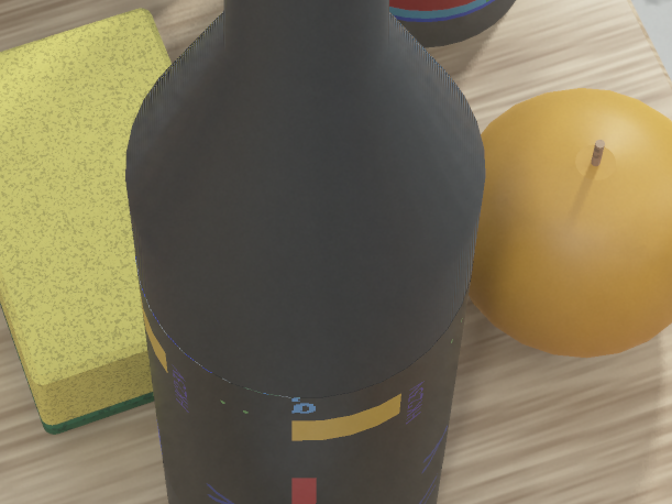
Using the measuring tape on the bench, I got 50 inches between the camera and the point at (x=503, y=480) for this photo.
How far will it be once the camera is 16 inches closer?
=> 34 inches.
